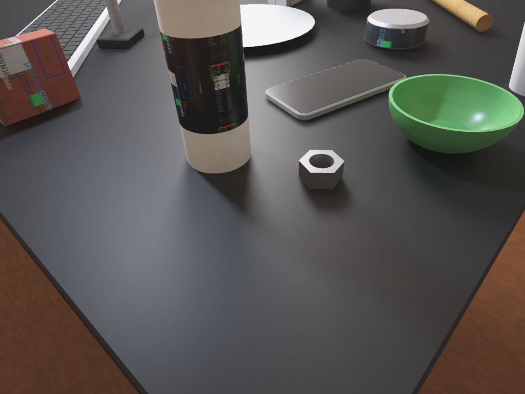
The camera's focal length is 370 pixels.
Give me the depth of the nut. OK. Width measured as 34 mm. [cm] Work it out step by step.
Actual size ~ 3.4 cm (given)
Opposite edges: (299, 168), (343, 170)
Size in the image = sqrt((343 - 299)**2 + (170 - 168)**2) = 44 px
Depth = focal length * actual size / size in the image = 370 * 3.4 / 44 = 28.6 cm
